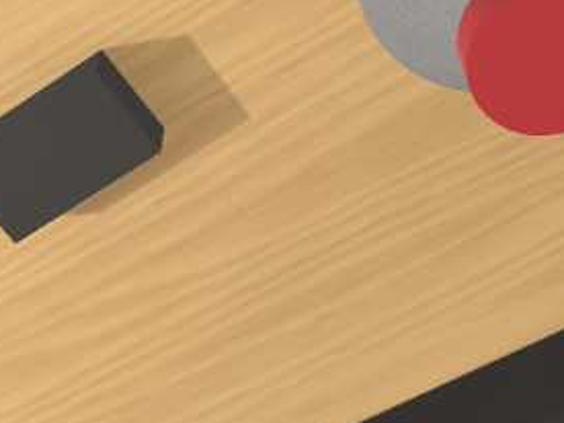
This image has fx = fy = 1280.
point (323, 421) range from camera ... 52 cm
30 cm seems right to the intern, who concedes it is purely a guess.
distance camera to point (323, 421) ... 52 cm
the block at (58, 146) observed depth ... 43 cm
